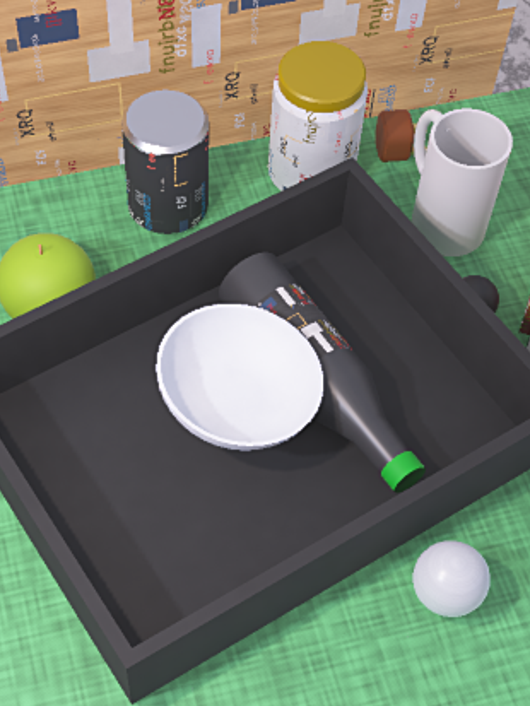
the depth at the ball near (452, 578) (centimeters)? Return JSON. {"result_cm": 88.3}
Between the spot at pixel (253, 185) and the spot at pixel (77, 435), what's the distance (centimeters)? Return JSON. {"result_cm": 31.2}
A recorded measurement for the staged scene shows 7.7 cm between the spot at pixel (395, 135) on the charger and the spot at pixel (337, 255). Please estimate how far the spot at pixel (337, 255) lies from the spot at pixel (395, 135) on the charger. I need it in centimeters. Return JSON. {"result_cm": 7.7}
